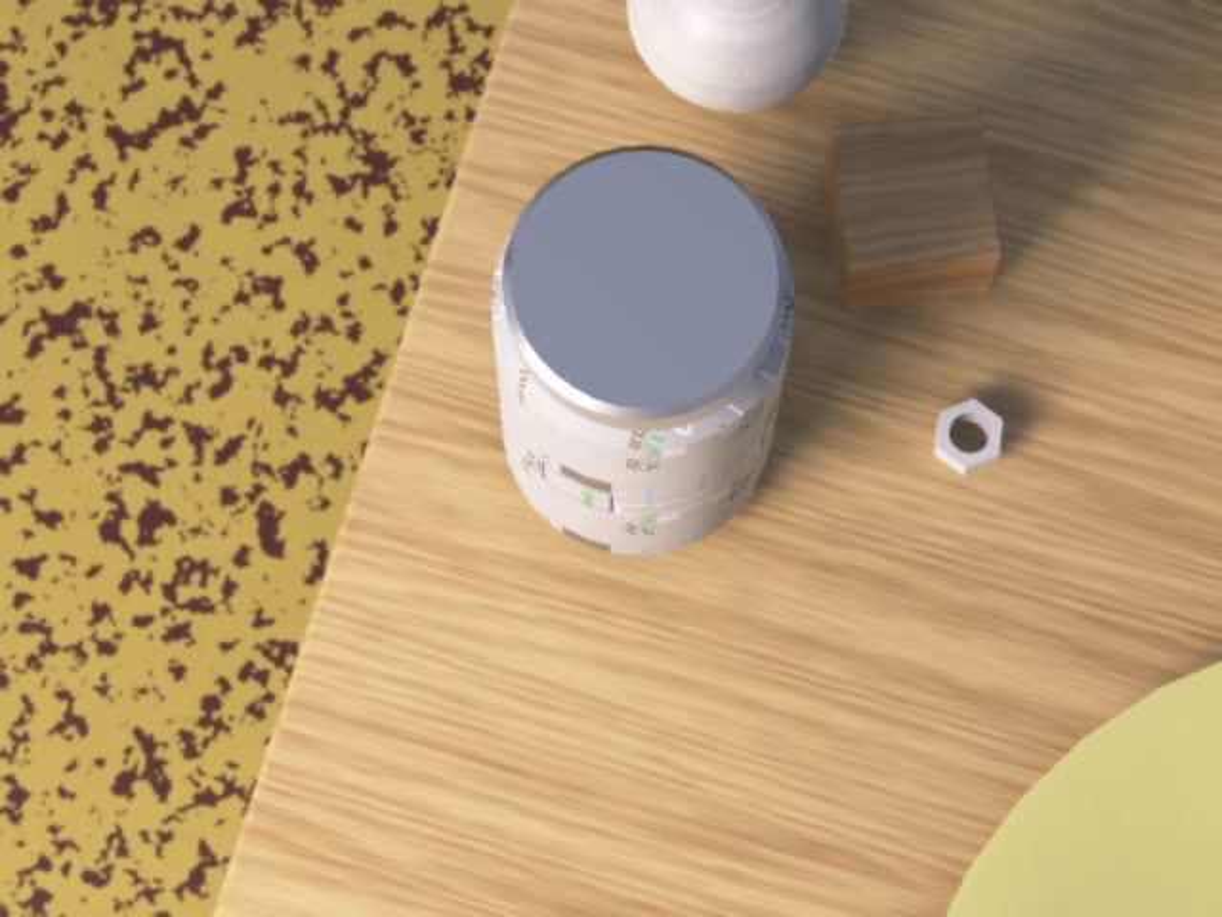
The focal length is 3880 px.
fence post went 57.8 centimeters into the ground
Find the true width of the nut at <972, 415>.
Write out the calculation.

Depth ~ 99.1 cm
Endpoints: (936, 433), (998, 440)
Size in pixels = sqrt((998 - 936)**2 + (440 - 433)**2) = 62 px
True size = depth * size in pixels / focal length = 99.1 * 62 / 3880 = 1.6 cm
